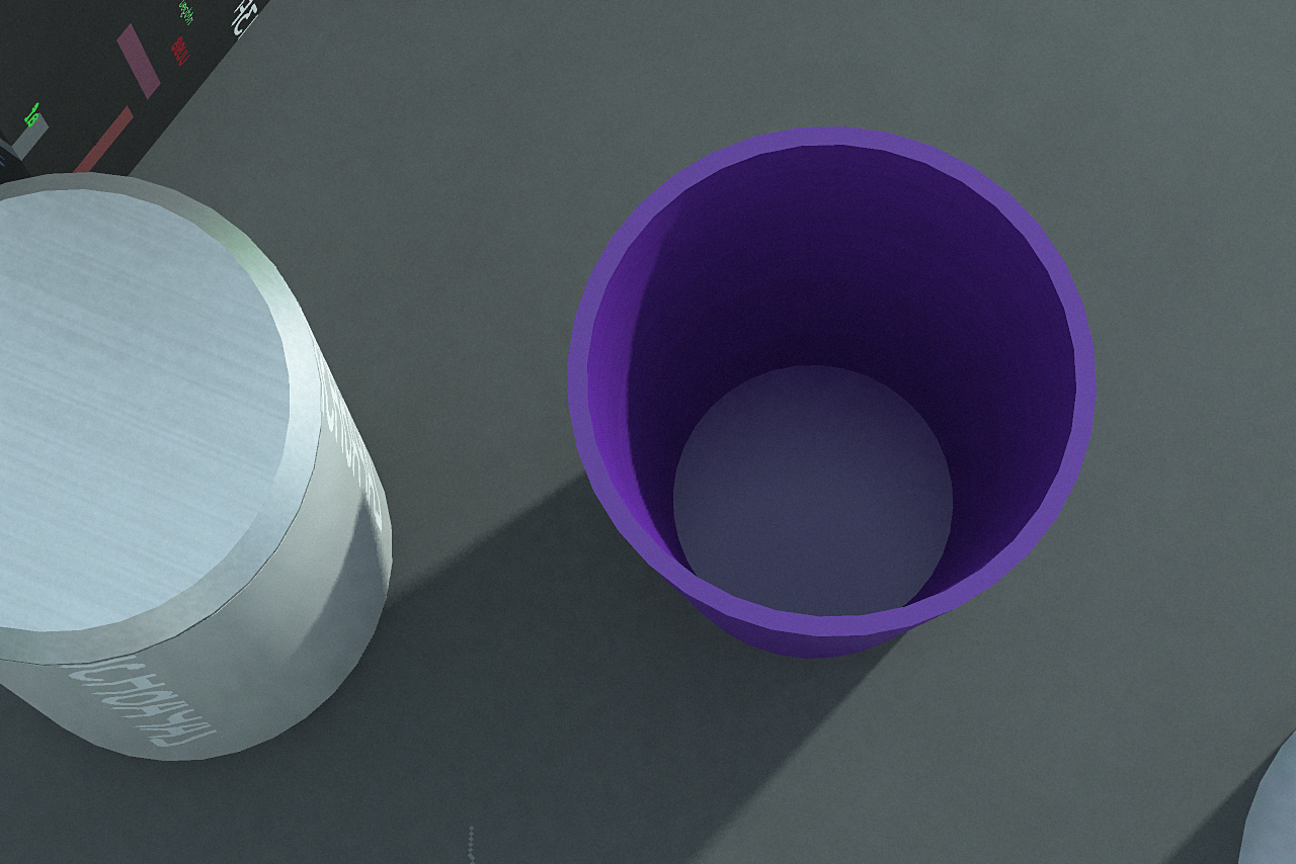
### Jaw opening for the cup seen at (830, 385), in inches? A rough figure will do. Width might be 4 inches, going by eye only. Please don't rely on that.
3

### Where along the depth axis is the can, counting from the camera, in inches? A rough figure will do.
17

